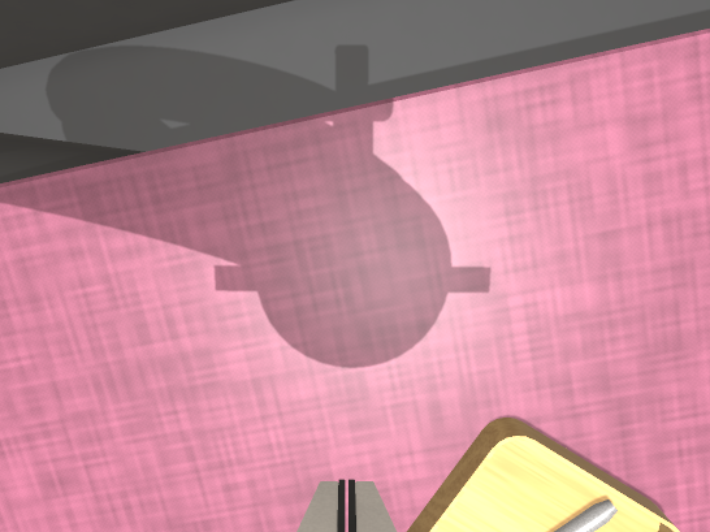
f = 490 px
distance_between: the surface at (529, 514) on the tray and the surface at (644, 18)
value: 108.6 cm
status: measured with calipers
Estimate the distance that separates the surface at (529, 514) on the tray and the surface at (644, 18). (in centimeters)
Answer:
108.6 cm
